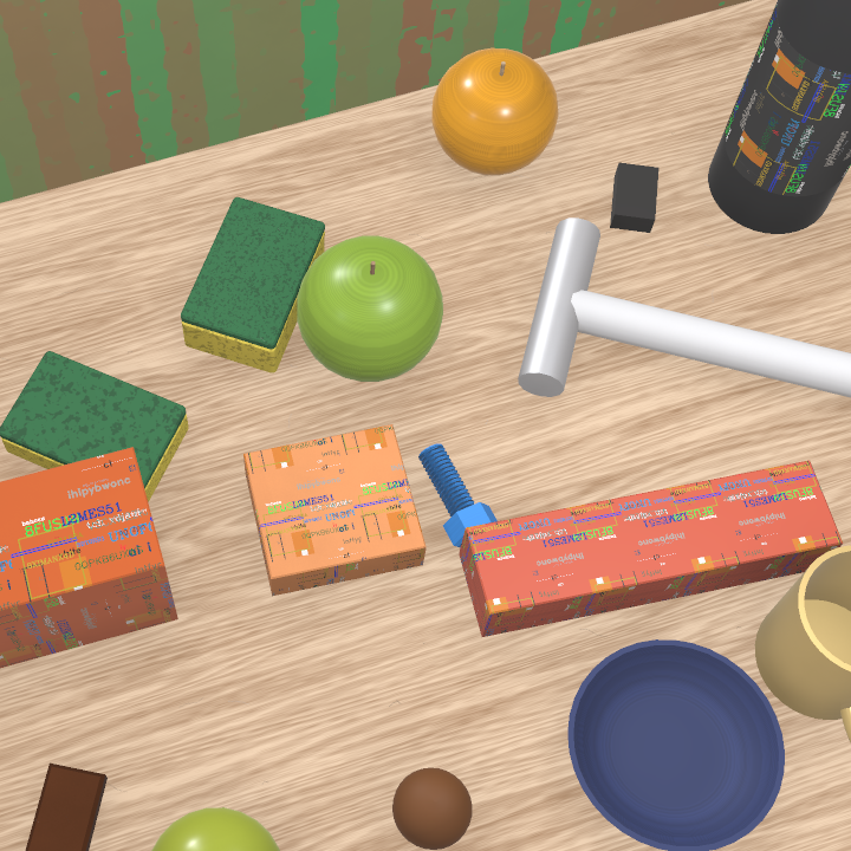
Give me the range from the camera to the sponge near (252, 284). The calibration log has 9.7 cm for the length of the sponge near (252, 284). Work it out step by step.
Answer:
Real size = 9.7 cm, as given
Opposite edges: (223, 357), (281, 209)
Size in pixels = √((281 − 223)² + (357 − 209)²) = 159 px
Focal length ≈ 1460 px
Depth = focal length × real size ÷ size in pixels = 1460 × 9.7 ÷ 159 = 89.1 cm
